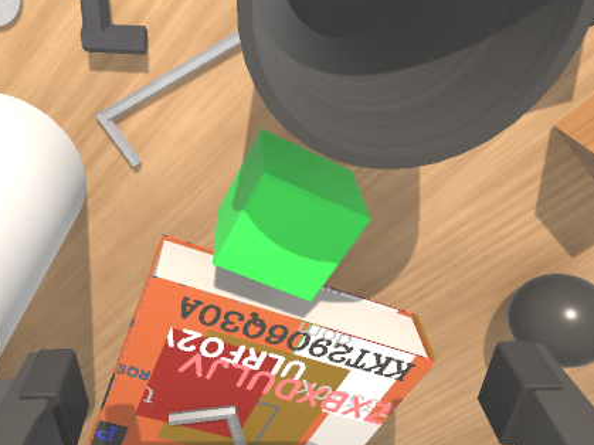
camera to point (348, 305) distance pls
roughly 23.1 cm
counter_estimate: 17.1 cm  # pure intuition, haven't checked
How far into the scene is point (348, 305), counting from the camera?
roughly 23.1 cm
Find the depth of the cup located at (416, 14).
roughly 15.8 cm
